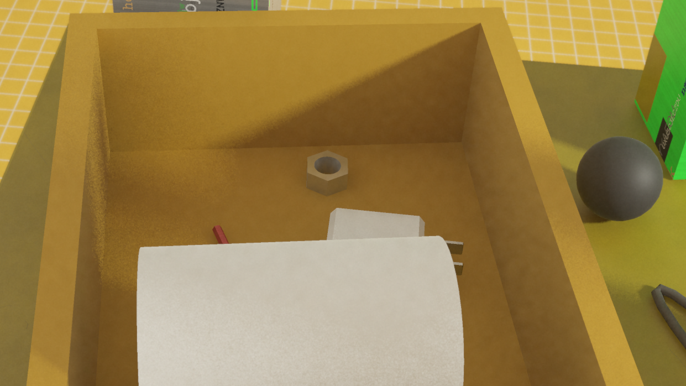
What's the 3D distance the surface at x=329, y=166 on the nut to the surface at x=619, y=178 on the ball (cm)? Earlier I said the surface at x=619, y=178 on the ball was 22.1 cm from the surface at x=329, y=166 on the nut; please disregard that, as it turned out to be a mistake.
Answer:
13.7
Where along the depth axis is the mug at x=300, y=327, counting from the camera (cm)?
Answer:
36.5
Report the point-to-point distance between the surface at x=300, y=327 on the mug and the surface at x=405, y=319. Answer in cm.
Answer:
3.4
